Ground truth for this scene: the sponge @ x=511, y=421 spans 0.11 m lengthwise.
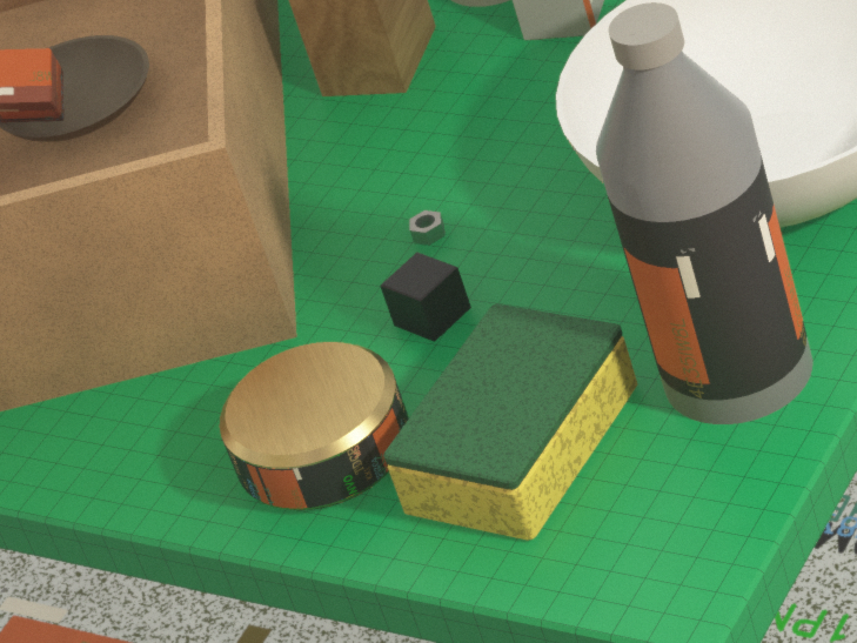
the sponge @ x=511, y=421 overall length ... 0.11 m
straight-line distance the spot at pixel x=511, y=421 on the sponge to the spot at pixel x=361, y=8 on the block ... 0.32 m
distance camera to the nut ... 1.54 m
